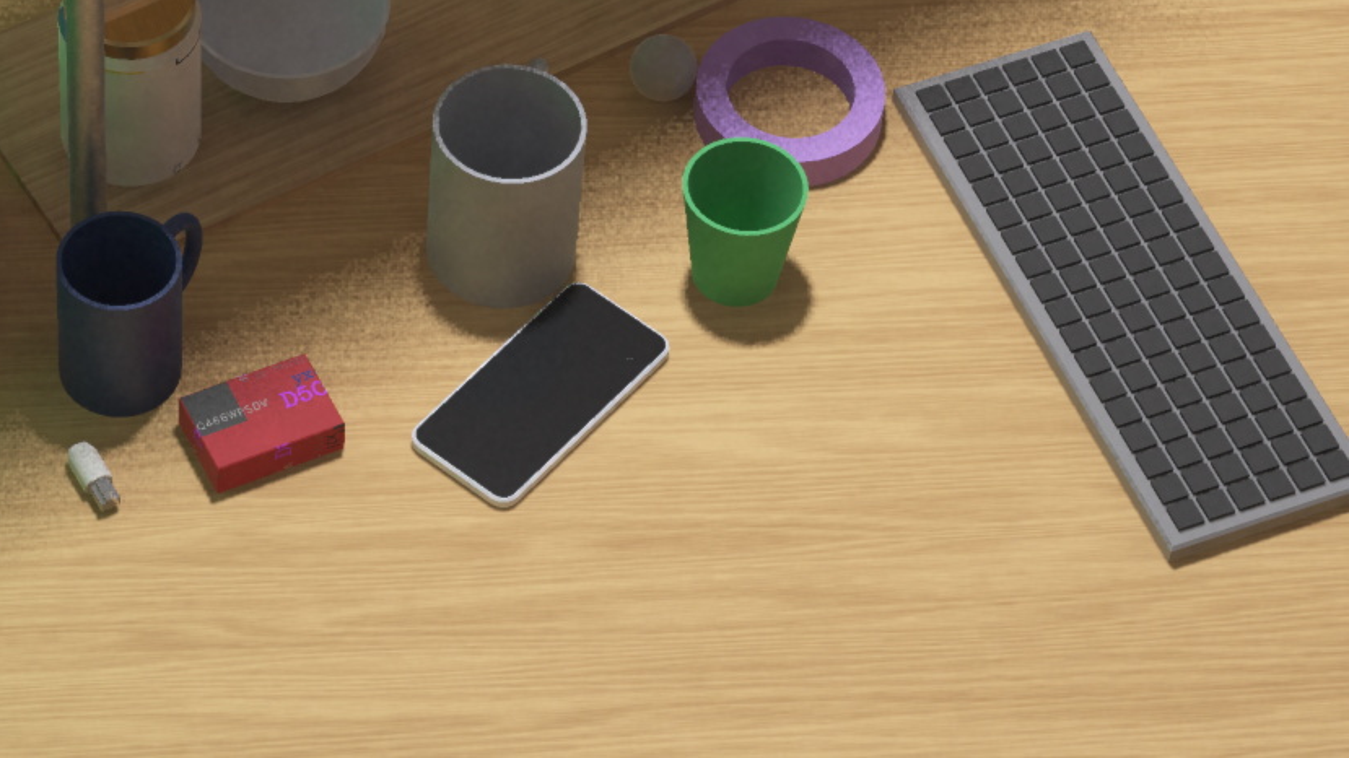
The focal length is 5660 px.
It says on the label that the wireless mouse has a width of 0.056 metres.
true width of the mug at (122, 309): 0.07 metres
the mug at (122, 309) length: 0.12 metres
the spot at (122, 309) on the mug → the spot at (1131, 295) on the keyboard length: 0.59 metres
